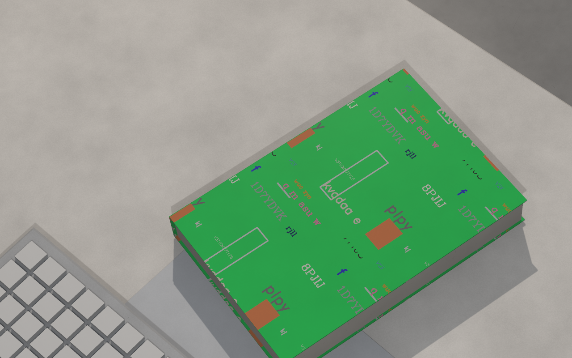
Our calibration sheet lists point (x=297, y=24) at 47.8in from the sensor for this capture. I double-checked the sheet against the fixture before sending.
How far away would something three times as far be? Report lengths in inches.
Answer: 143.4in.
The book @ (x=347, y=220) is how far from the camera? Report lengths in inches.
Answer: 42.9in.
